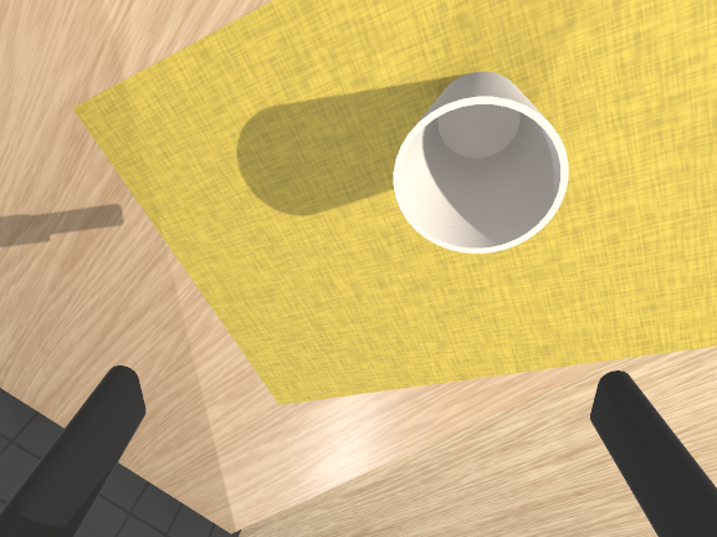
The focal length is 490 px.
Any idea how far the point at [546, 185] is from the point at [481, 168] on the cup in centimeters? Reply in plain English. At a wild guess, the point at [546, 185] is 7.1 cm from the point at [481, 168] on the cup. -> From the point at [481, 168] on the cup to the point at [546, 185] it is 6.4cm.
